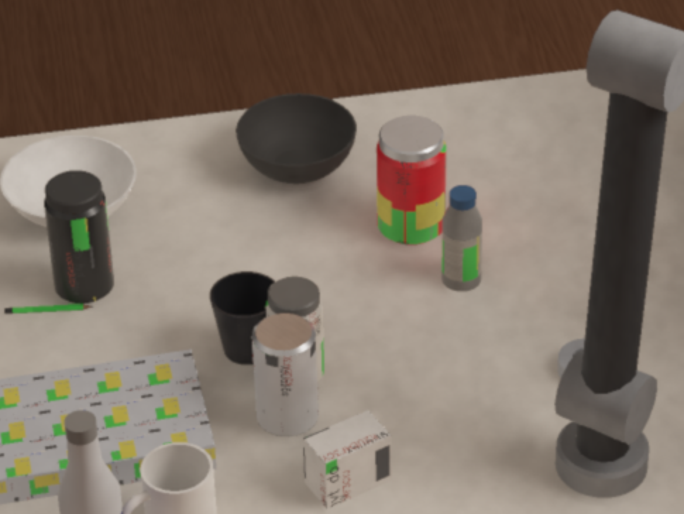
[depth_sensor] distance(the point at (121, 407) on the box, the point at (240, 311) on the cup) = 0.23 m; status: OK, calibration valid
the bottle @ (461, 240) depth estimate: 3.13 m
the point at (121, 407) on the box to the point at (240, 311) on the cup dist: 0.23 m
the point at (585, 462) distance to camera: 2.88 m
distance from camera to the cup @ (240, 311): 3.11 m
